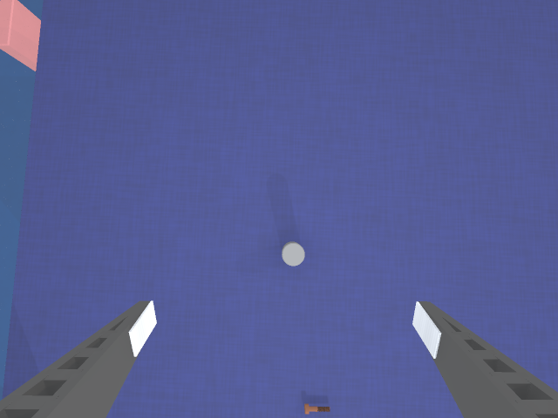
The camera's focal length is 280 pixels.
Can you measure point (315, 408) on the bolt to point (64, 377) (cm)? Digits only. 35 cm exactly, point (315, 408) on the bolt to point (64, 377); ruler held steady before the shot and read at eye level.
35

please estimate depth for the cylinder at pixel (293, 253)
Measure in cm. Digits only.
31.4

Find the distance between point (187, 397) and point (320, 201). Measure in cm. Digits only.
29.4

